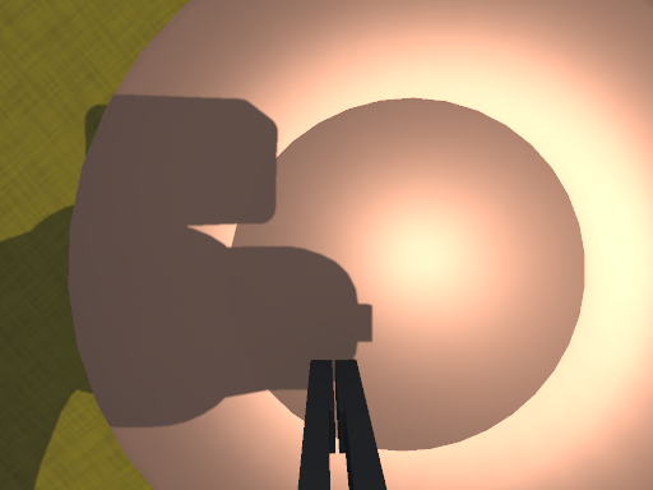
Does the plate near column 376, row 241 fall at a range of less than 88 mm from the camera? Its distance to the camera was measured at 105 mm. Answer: nope
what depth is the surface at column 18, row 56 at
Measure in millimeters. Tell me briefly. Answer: 102 mm.
